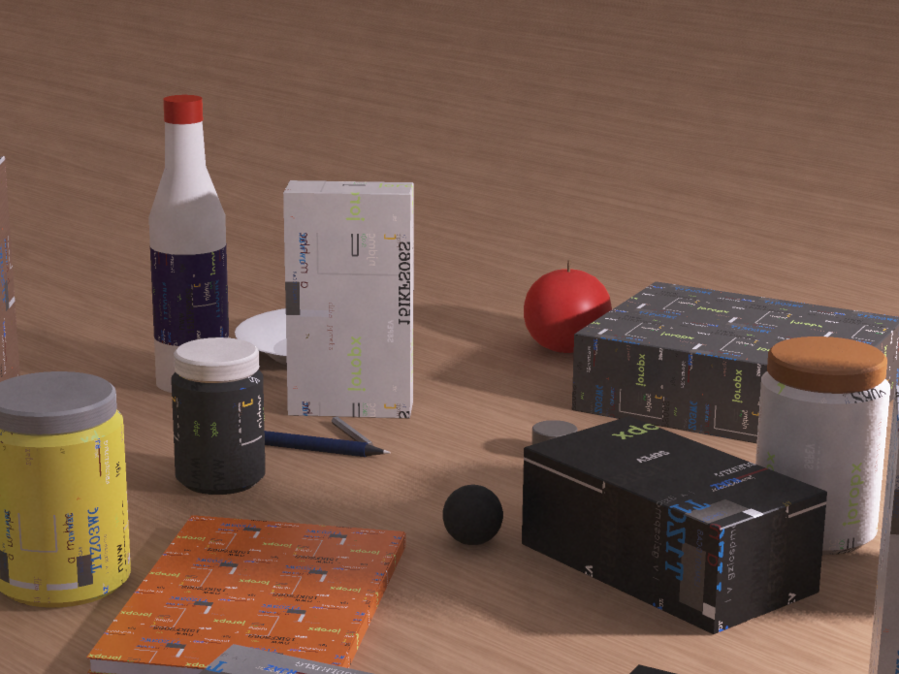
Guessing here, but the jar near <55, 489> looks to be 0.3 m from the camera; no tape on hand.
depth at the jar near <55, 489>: 1.2 m
